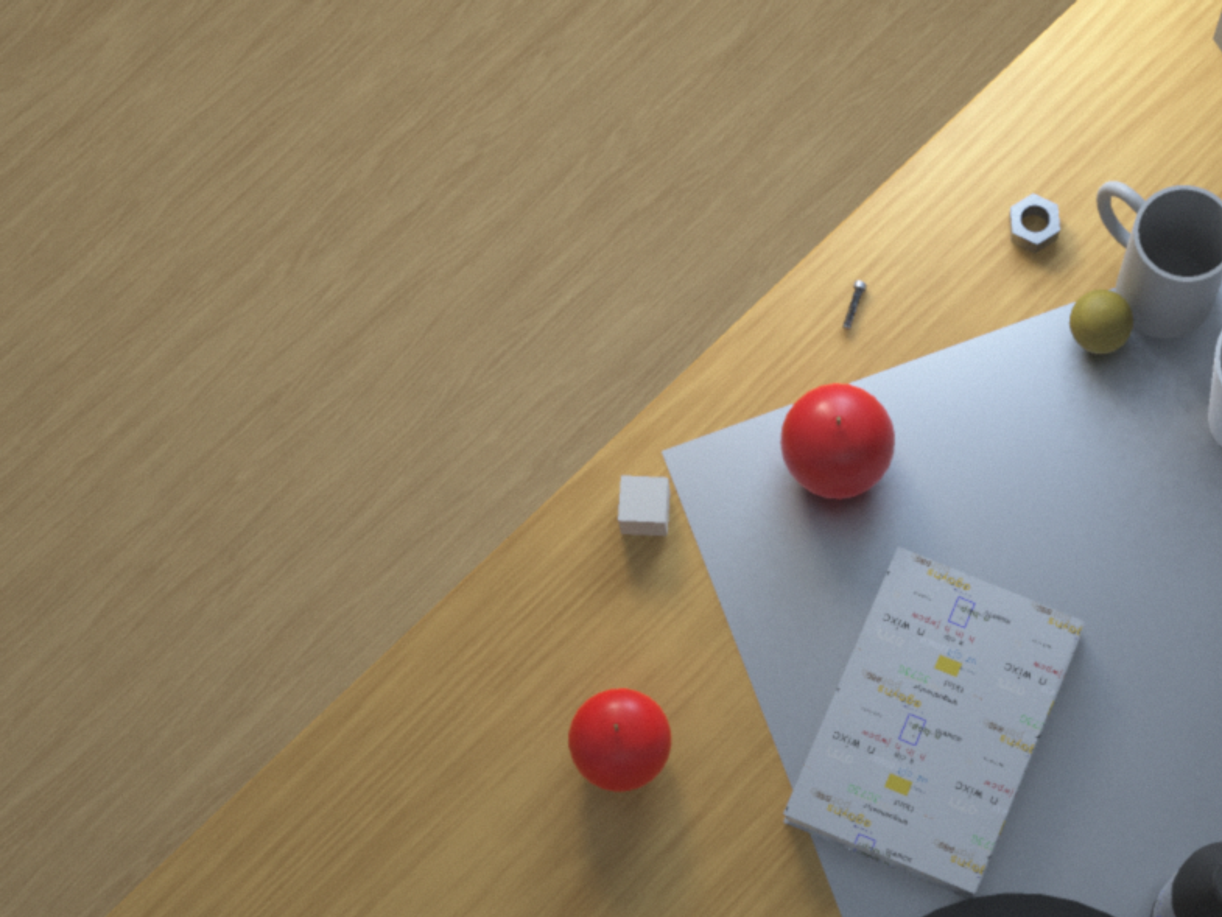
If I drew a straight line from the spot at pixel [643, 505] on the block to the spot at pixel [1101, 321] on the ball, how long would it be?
33 centimeters
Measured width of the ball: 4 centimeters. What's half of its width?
2 centimeters
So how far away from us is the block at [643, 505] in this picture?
170 centimeters
